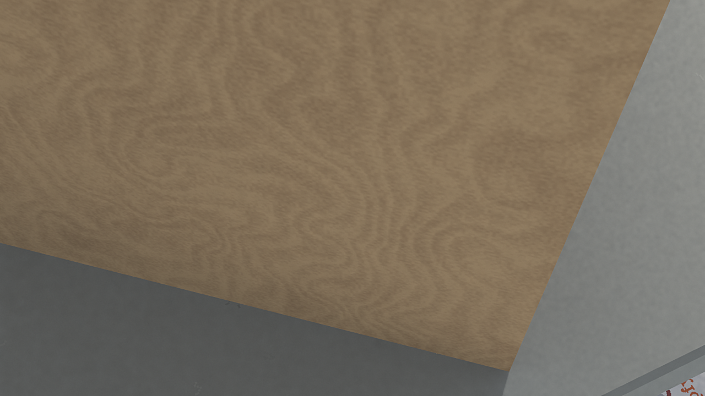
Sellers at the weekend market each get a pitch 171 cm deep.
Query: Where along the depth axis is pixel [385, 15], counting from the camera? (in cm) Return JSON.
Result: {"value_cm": 15}
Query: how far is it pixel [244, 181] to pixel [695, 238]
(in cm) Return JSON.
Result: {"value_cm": 14}
